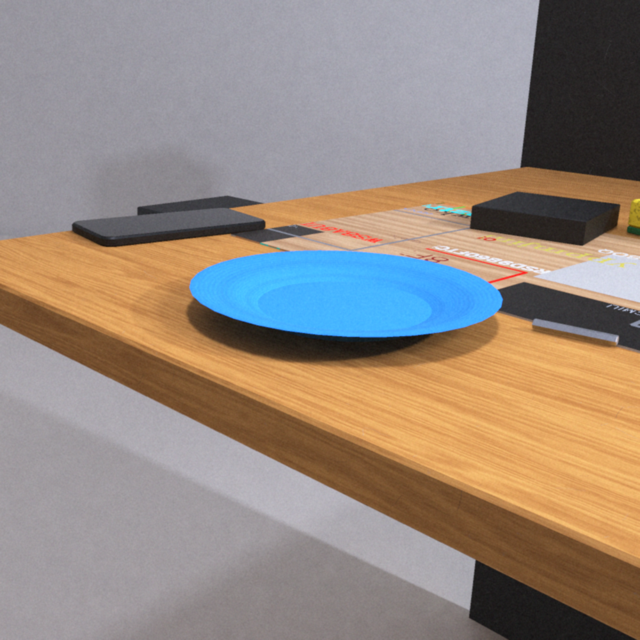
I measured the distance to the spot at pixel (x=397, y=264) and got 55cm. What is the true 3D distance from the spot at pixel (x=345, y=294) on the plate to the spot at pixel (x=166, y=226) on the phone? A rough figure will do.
22cm
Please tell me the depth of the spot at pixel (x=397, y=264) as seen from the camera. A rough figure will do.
55cm
